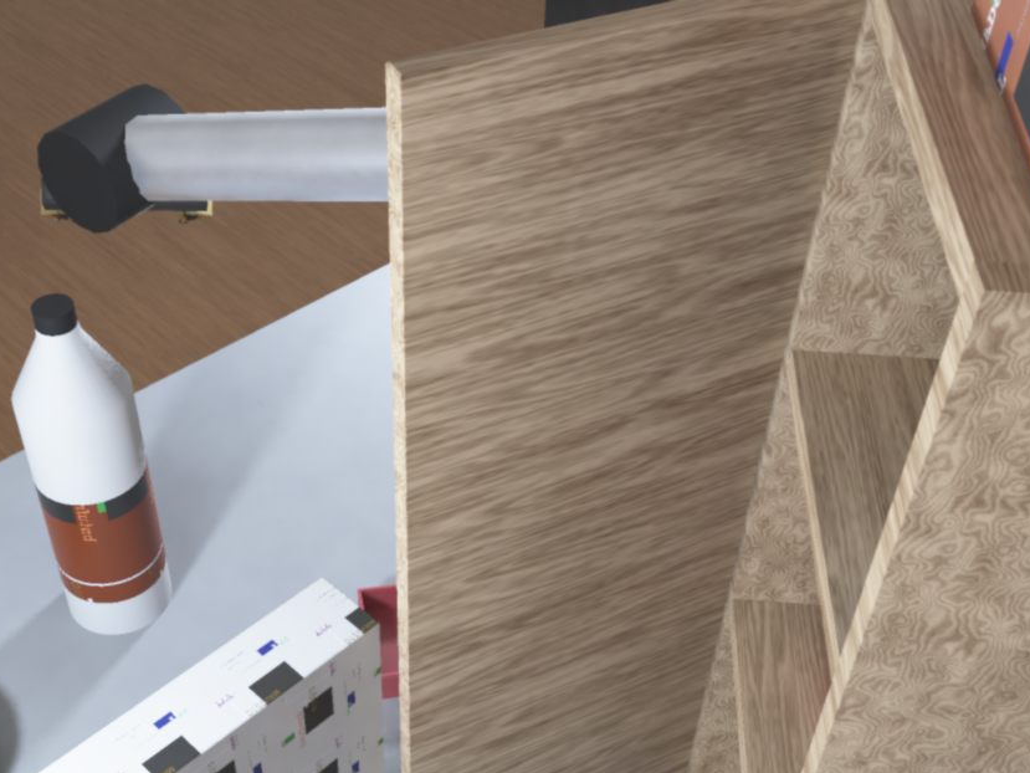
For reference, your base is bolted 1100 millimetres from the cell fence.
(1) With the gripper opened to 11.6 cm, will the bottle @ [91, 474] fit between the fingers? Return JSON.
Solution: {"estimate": true}
